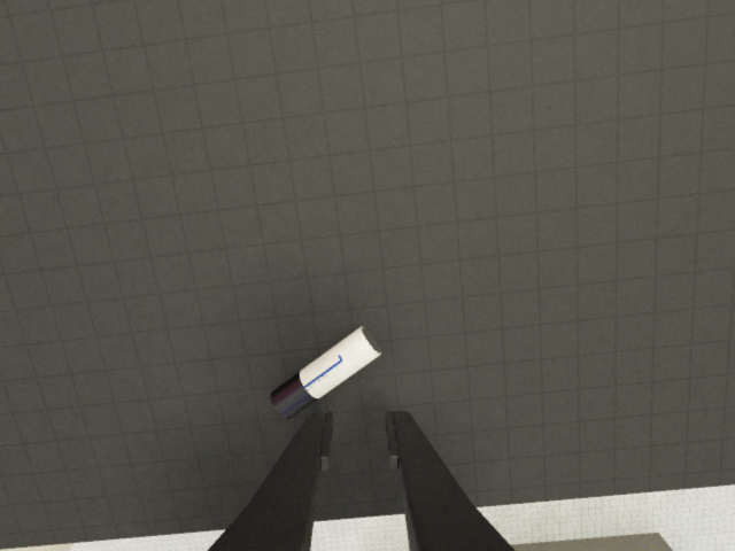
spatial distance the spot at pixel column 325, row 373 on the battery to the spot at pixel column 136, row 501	12 cm
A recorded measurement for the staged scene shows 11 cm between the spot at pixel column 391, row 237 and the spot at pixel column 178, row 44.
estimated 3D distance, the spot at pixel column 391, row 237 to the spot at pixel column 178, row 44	11 cm
